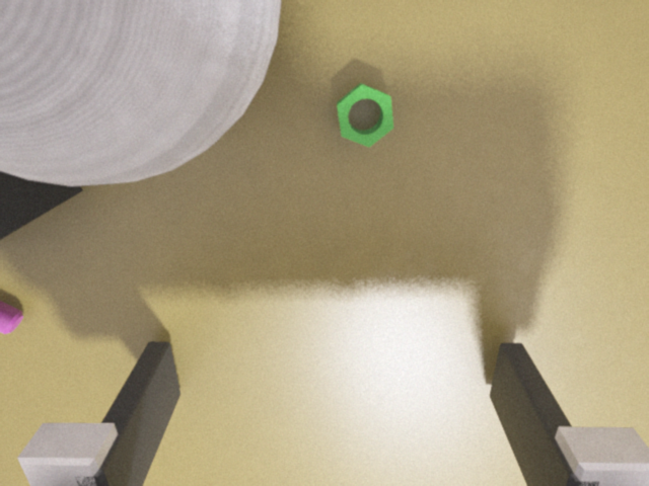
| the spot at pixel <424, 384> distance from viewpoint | 14.7 centimeters |
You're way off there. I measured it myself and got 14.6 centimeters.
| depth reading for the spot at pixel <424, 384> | 14.6 centimeters |
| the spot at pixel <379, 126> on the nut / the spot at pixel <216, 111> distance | 5 centimeters |
